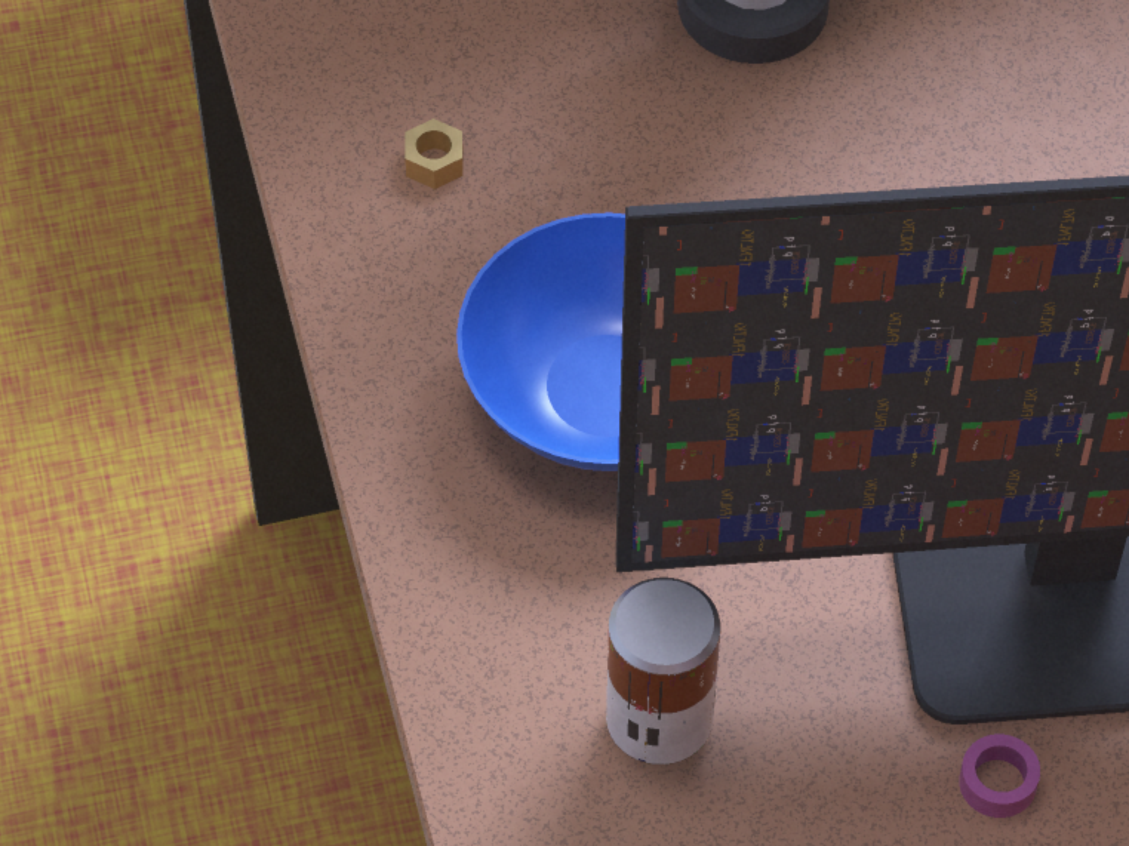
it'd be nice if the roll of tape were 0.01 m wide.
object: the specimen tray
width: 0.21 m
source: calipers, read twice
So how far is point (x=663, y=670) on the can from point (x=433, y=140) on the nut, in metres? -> About 0.51 m apart.
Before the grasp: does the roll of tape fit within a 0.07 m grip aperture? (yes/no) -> Yes.
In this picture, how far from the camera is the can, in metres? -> Its depth is about 2.06 m.
